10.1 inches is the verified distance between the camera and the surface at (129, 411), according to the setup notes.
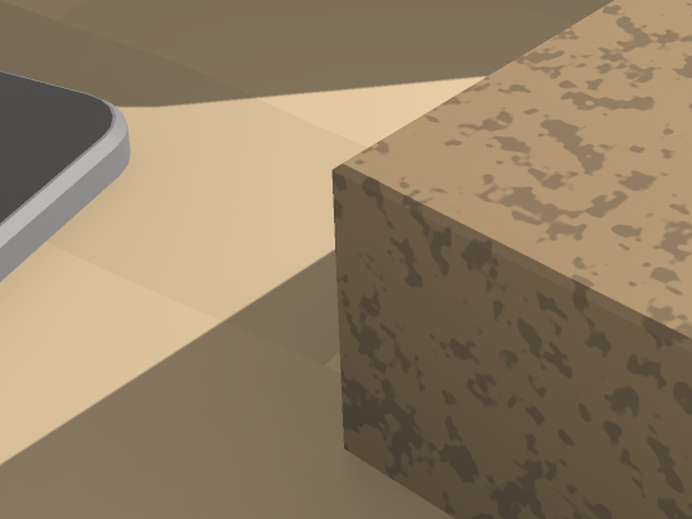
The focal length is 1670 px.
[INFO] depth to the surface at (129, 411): 10.1 inches
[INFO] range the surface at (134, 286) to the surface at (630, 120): 3.8 inches
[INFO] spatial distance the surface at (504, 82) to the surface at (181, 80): 4.6 inches
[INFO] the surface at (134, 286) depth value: 11.1 inches
